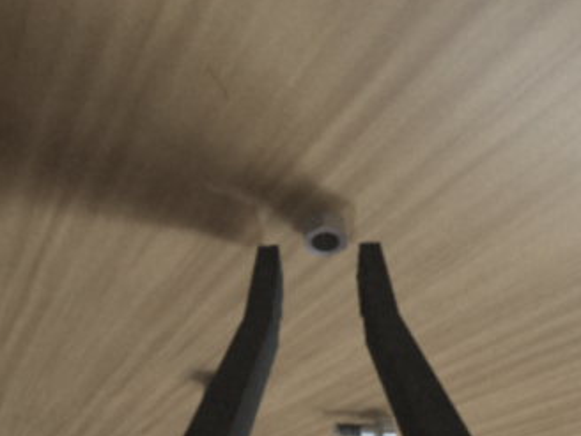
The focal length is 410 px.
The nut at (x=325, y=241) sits 13cm from the camera.
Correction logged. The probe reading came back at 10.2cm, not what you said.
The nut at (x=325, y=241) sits 10.2cm from the camera.
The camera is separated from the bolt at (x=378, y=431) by 18.6cm.
